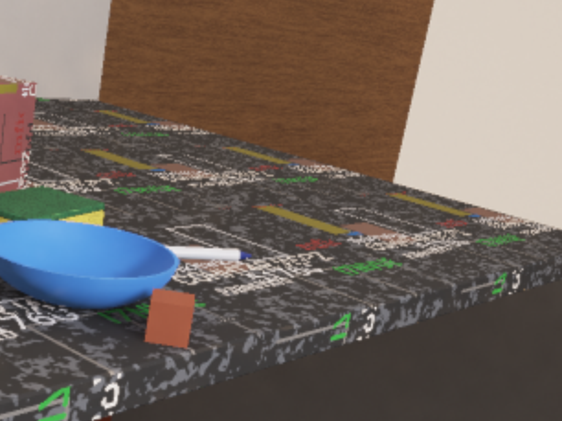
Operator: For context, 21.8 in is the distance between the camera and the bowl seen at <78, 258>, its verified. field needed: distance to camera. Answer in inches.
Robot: 21.8 in
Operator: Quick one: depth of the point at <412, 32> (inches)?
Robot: 166.6 in
